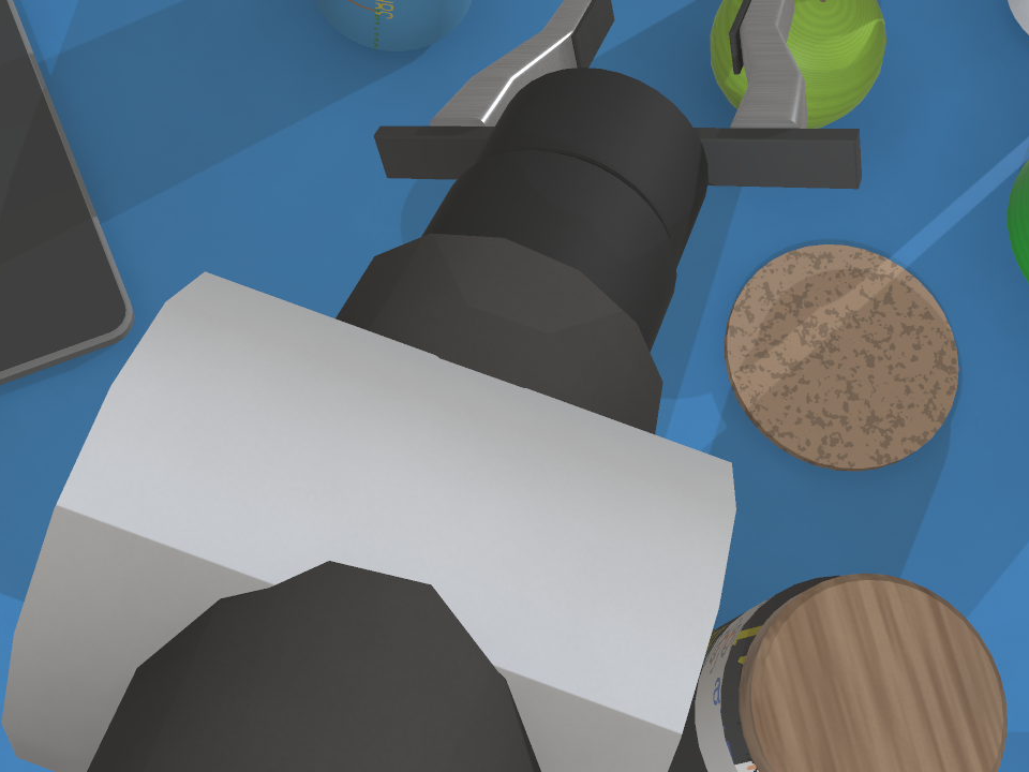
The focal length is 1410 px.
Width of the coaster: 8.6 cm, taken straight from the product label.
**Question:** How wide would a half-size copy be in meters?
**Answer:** 0.043

